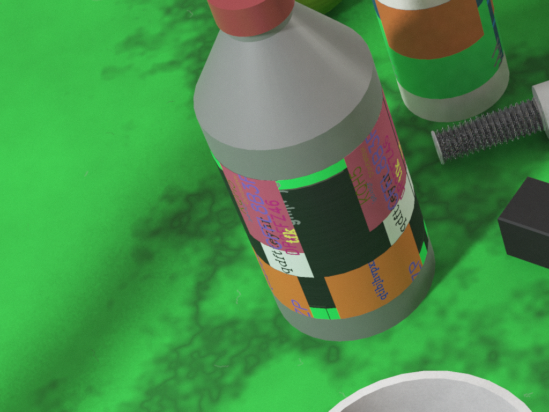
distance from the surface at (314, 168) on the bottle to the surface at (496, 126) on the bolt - 5.4 inches.
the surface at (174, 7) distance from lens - 34.8 inches.
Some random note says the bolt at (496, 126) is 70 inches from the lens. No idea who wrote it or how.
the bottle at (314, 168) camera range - 25.1 inches.
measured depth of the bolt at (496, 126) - 29.4 inches.
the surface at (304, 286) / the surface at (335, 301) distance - 0.6 inches.
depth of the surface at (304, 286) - 27.2 inches.
